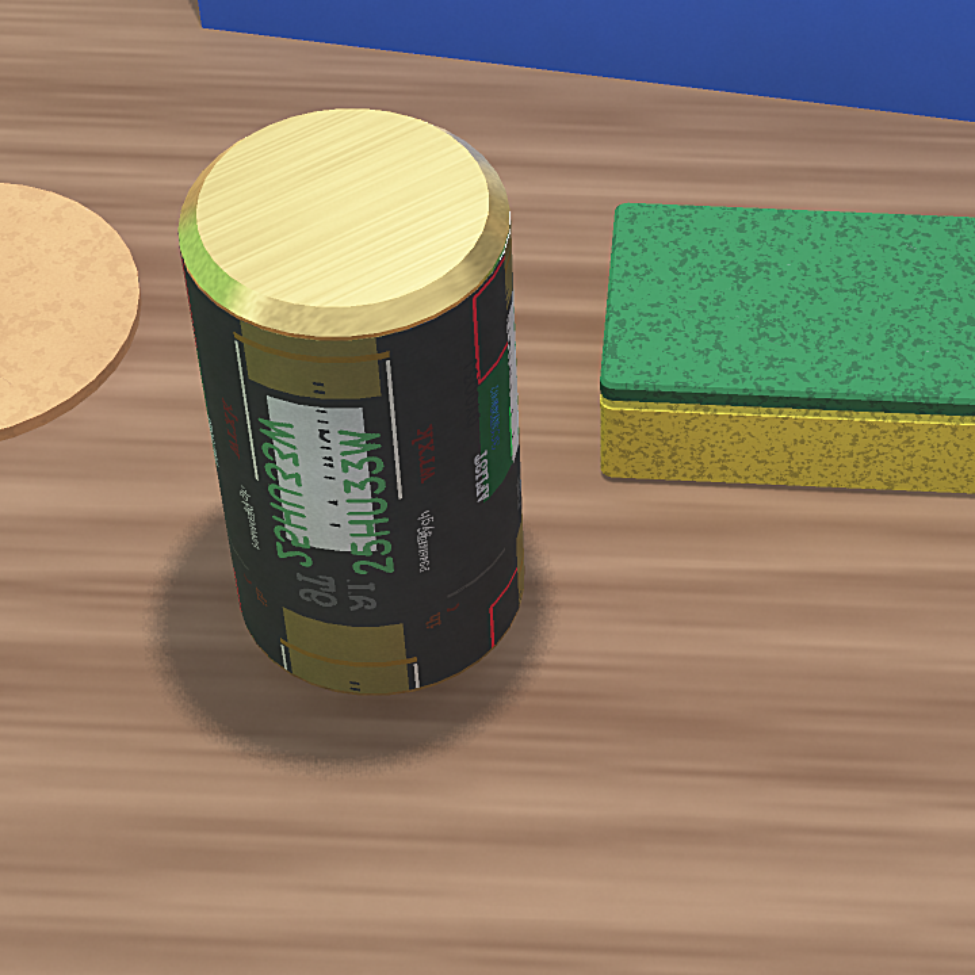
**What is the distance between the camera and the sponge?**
approximately 62.5 centimeters

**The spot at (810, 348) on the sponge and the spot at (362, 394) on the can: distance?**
approximately 14.1 centimeters

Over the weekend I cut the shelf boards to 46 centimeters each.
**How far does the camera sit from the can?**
approximately 52.1 centimeters

